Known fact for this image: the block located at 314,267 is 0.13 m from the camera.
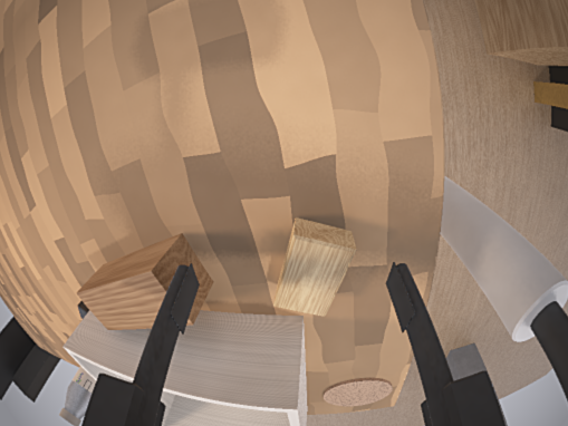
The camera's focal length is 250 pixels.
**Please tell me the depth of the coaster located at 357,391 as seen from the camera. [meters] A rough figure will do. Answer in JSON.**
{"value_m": 0.23}

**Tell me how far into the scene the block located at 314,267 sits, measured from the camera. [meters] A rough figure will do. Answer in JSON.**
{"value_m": 0.13}

